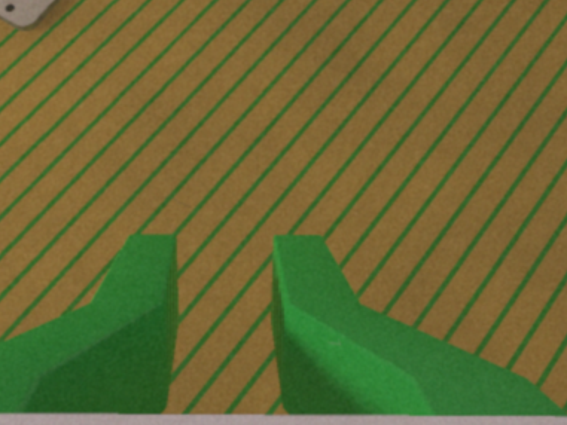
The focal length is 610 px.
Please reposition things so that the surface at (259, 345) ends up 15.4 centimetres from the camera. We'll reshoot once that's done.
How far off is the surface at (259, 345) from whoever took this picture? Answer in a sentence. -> The depth is 20.6 centimetres.
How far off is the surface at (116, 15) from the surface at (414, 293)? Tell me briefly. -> Close to 16.1 centimetres.
